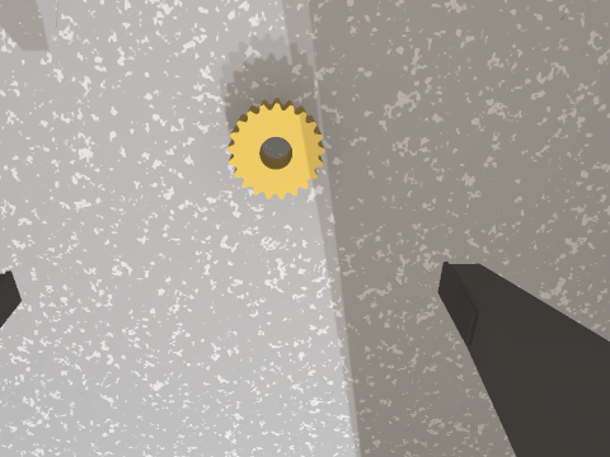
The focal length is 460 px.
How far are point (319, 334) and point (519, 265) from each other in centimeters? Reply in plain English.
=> About 6.7 cm.
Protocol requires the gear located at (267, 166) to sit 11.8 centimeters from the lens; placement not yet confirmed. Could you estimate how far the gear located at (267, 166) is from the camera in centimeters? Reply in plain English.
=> Its depth is about 11.9 cm.
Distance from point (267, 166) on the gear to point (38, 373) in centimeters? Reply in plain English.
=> Around 11.4 cm.
